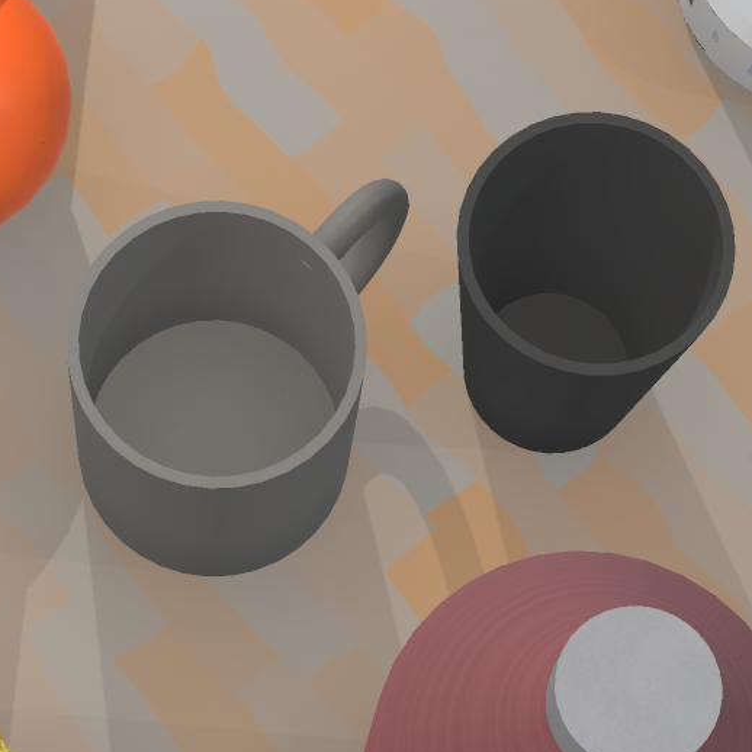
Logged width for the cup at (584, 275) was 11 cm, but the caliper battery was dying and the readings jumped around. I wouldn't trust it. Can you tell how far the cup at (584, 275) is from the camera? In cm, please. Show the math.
True span ≈ 6.8 cm
Edges: (459, 287), (731, 274)
Span in the image = sqrt((731 - 459)^2 + (287 - 274)^2) = 272 px
Focal length ≈ 3380 px
Depth = focal length * true span / span in the image = 3380 * 6.8 / 272 = 84.5 cm
